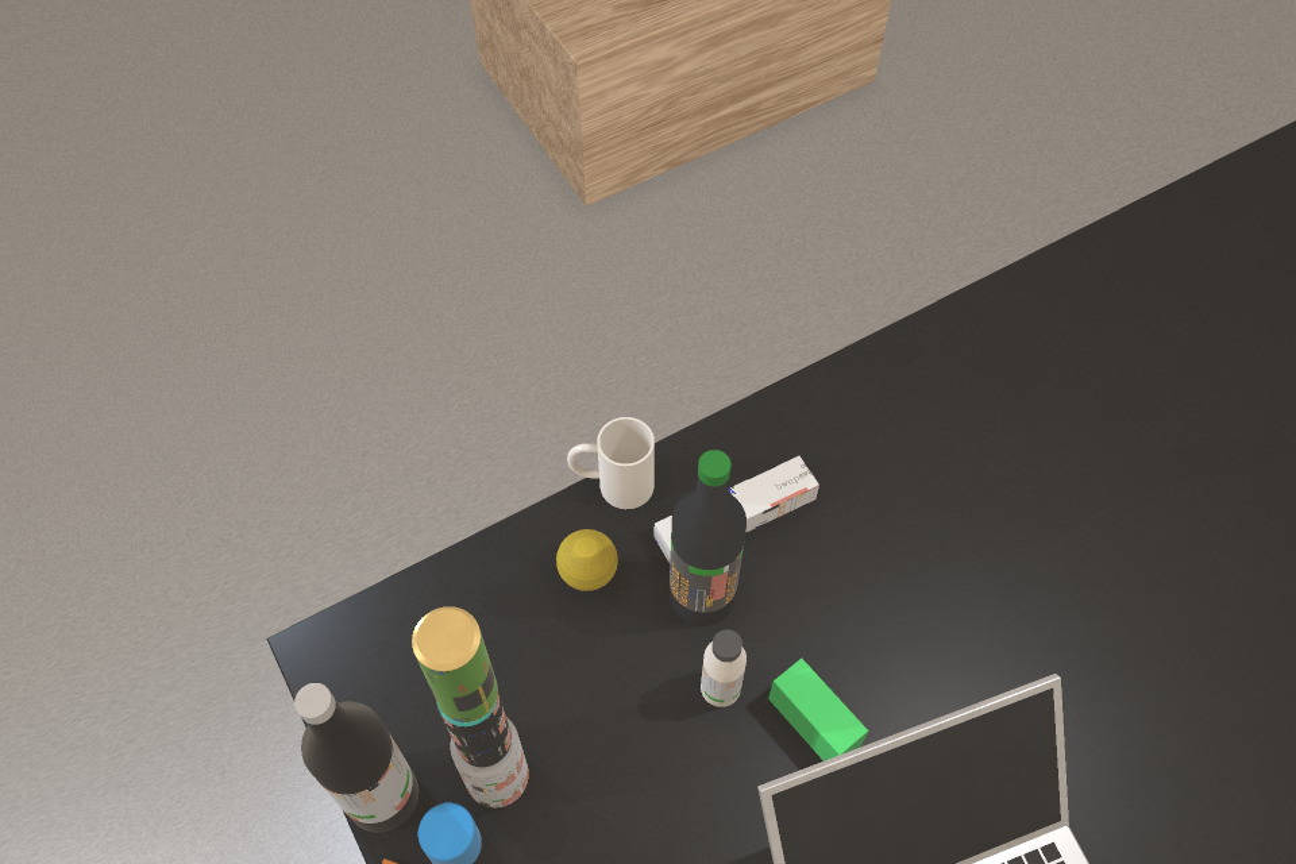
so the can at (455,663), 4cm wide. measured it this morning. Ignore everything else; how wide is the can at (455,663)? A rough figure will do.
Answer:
The width of the can at (455,663) is 4cm.
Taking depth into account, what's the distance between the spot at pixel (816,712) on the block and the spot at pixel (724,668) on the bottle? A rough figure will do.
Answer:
The 3D distance between the spot at pixel (816,712) on the block and the spot at pixel (724,668) on the bottle comes to 9cm.
